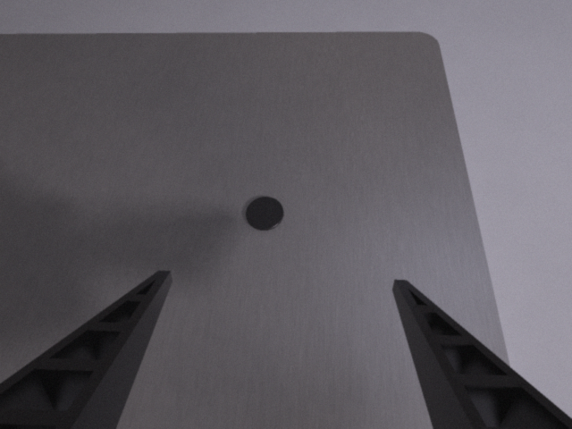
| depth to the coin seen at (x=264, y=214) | 0.21 m |
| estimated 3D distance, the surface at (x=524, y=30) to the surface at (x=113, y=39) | 0.35 m |
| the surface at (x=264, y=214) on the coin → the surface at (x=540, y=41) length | 0.27 m |
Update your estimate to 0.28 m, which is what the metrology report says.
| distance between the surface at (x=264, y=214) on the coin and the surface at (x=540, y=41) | 0.28 m |
